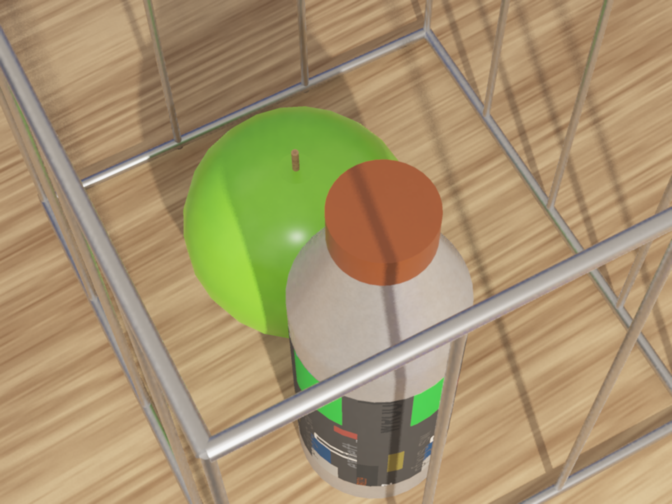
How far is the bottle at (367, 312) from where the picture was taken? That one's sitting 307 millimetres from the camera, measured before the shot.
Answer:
307 millimetres
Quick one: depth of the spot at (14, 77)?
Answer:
~259 millimetres
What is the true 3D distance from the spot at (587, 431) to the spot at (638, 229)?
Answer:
~127 millimetres
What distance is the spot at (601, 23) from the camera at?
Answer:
~358 millimetres
